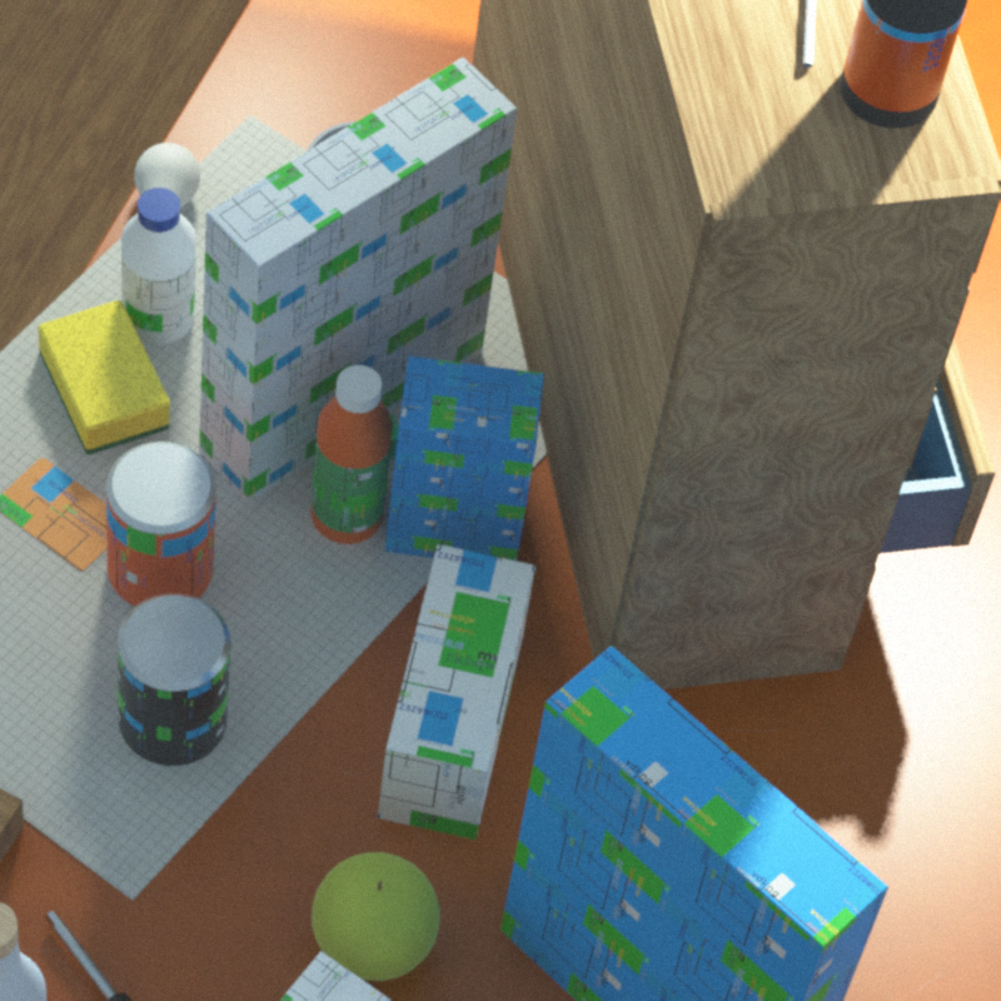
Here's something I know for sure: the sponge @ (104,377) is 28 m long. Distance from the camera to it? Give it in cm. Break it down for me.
28 m can't be right, so I'll go by the picture.
True size ≈ 10.5 cm
Edges: (74, 312), (133, 440)
Apparent size = √((133 - 74)² + (440 - 312)²) = 141 px
Focal length ≈ 3520 px
Depth = focal length × true size / apparent size = 3520 × 10.5 / 141 = 262.1 cm
